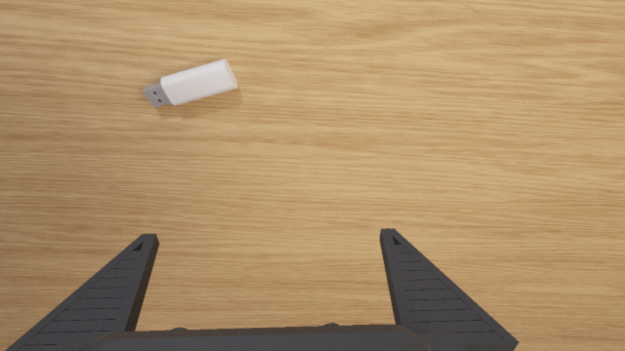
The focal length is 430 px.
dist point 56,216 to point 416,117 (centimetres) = 26.4
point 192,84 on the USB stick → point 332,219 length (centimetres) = 14.6
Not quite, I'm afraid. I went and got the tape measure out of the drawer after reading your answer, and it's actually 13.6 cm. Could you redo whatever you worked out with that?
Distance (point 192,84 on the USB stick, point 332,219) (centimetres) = 13.6
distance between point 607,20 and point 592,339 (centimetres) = 35.4
